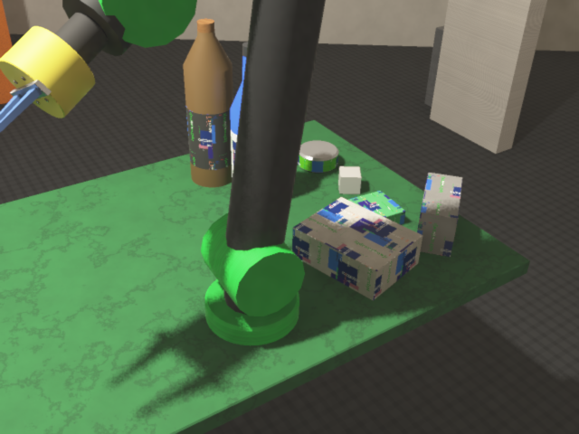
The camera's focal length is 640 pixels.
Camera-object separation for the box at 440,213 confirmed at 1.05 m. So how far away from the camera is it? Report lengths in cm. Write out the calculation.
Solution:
Distance: about 105.0 cm (as stated)
So the depth is 105.0 cm.
